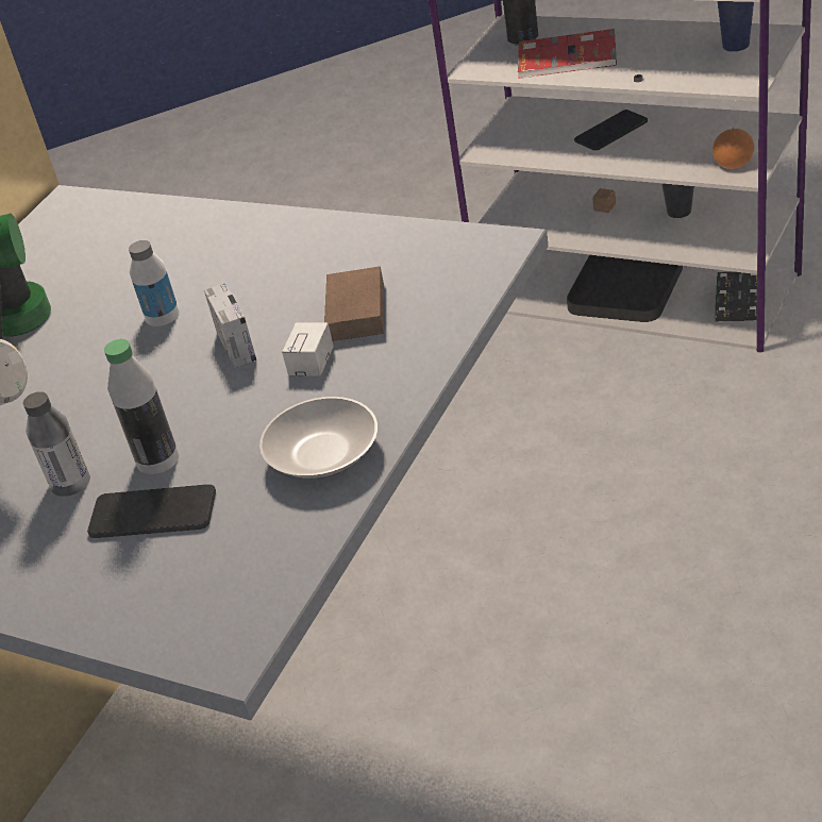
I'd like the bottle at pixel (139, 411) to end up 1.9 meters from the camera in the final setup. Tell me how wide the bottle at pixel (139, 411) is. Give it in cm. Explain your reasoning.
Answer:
Distance: about 166.0 cm
Endpoints: (117, 413), (158, 398)
Apparent size = sqrt((158 - 117)^2 + (413 - 398)^2) = 44 px
Focal length: about 1430 px
True size = distance * apparent size / focal length = 166.0 * 44 / 1430 = 5.1 cm
